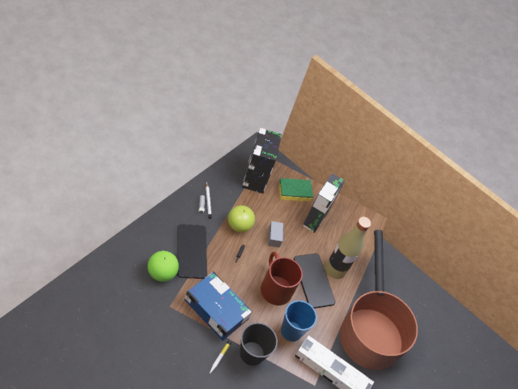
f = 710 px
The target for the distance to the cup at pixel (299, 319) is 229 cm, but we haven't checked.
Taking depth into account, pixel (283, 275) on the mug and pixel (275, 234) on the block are 12 cm apart.
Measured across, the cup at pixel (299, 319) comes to 10 cm.
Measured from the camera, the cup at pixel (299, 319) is 175 cm away.
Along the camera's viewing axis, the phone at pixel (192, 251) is 182 cm out.
